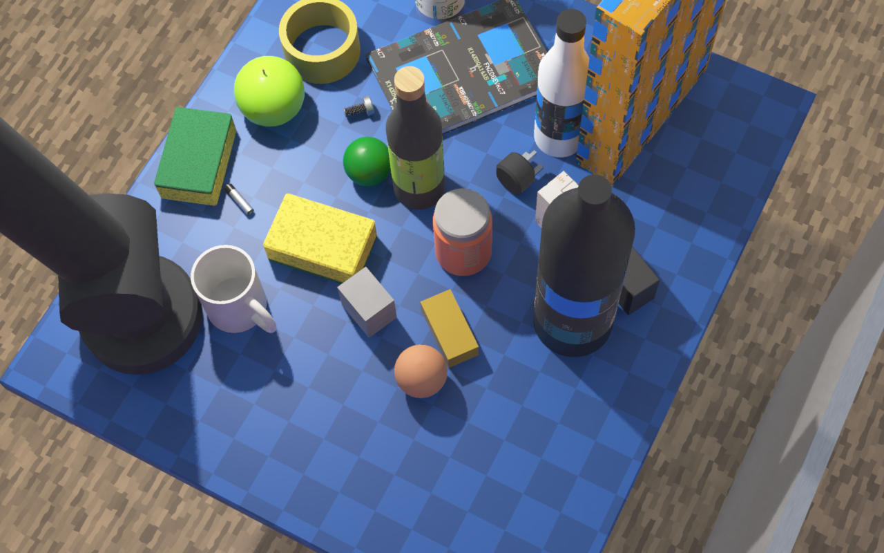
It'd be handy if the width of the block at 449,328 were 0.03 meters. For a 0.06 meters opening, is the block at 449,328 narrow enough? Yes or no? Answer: yes
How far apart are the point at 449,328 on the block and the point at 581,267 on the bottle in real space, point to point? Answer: 0.25 meters
